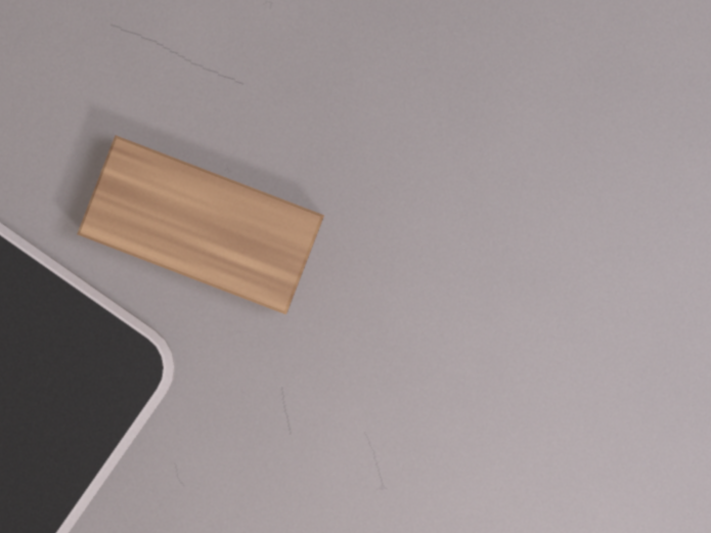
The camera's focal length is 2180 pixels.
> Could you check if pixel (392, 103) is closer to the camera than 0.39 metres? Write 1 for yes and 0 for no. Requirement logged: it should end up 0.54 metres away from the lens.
0
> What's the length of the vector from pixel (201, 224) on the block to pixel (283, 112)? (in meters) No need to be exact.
0.04 metres
